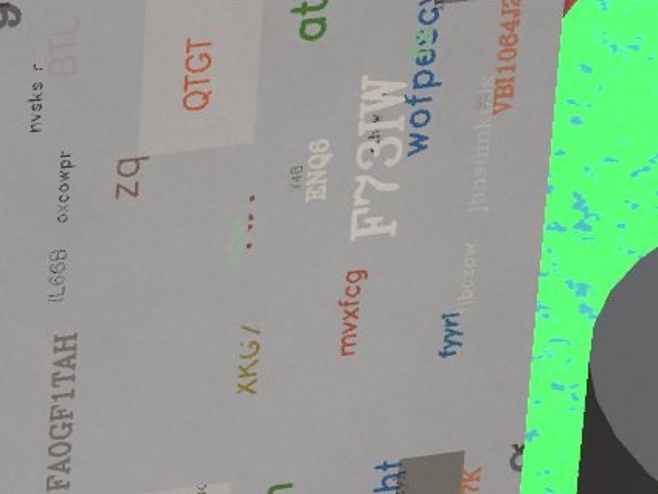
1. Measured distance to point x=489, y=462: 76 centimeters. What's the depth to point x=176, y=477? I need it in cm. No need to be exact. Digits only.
75
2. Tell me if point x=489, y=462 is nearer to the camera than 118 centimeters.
Yes.
